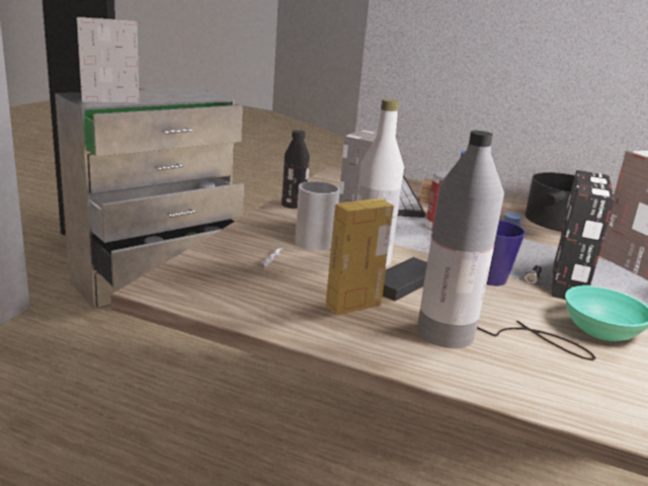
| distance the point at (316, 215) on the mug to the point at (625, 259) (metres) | 0.624 |
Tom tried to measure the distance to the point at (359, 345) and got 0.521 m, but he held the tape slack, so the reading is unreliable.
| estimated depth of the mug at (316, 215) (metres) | 1.199 |
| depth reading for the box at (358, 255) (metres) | 0.973 |
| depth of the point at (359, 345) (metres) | 0.92 |
